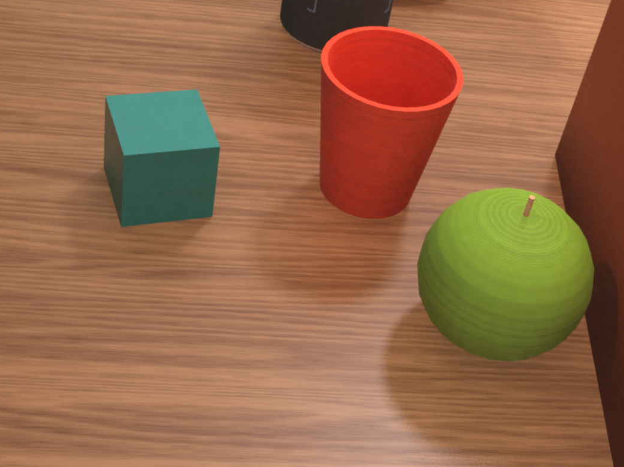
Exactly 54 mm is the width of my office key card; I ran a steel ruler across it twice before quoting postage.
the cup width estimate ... 60 mm.
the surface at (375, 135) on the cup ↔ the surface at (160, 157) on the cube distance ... 100 mm.
